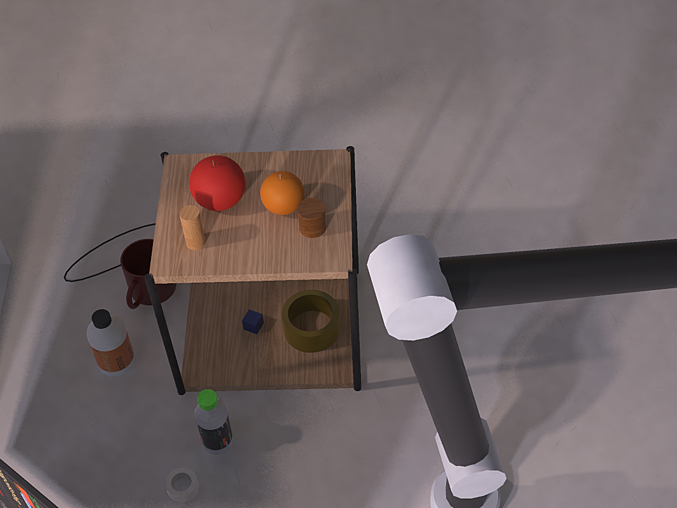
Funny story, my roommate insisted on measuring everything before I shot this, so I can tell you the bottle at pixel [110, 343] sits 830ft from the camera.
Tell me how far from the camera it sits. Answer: About 5.8ft, going by the photo. Is 830ft a typo?
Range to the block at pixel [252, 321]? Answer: I'd say 6.1ft.
